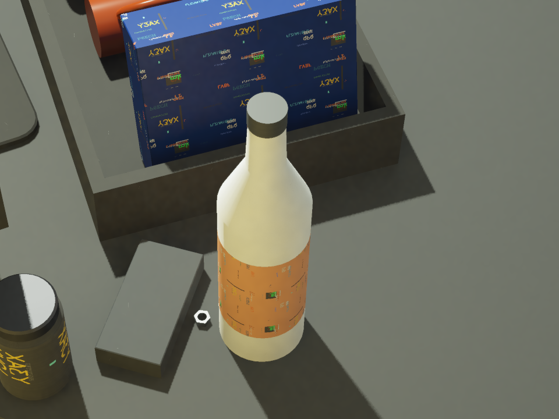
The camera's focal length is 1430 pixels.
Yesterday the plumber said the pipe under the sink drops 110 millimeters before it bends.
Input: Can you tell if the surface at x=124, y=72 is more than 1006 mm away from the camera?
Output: yes
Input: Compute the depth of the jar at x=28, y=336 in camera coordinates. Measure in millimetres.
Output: 1144
